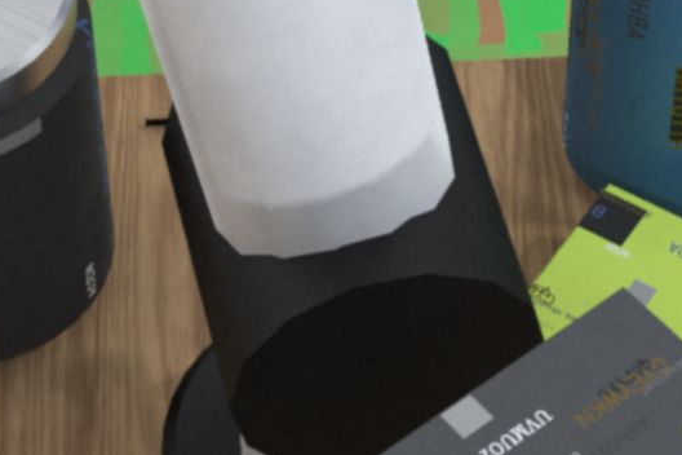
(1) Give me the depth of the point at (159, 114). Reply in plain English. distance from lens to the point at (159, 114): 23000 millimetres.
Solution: 23000 millimetres can't be right. It looks like about 985 millimetres.
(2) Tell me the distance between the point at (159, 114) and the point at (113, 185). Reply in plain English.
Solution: The distance is about 31 millimetres.
